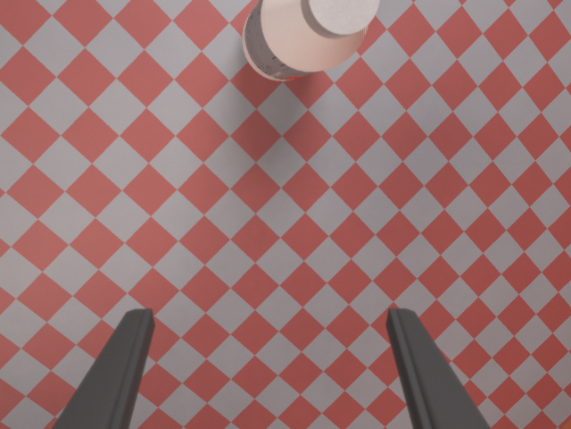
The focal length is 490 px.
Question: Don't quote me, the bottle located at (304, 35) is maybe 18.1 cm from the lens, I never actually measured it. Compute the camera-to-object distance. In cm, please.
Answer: The depth is 21.7 cm.

